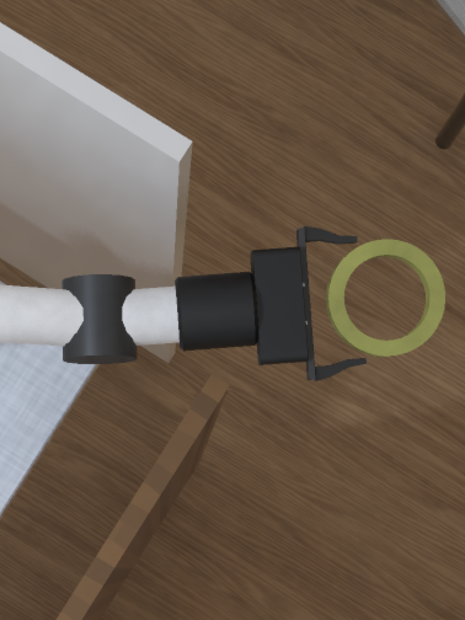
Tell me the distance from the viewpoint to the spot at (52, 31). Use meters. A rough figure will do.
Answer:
2.8 m
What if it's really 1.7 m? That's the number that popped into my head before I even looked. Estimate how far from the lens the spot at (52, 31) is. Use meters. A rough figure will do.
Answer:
2.8 m
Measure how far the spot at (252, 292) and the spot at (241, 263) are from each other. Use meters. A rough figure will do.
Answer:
1.3 m
